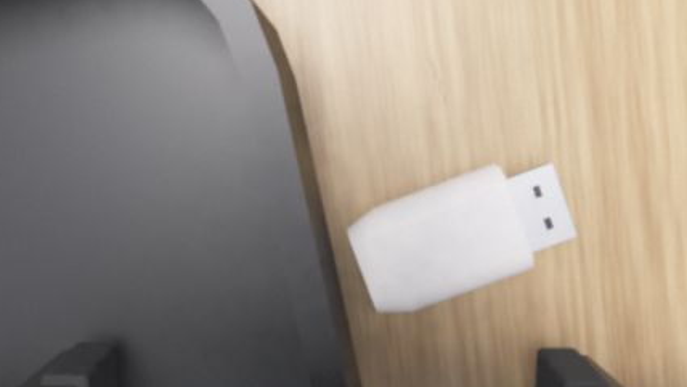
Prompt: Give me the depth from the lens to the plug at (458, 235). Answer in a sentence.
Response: The distance from the camera to the plug at (458, 235) is 135mm.

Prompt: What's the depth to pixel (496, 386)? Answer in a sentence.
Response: Pixel (496, 386) has a depth from the camera of 148mm.

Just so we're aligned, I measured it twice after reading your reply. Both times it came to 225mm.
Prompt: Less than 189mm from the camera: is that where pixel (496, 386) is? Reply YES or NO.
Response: NO

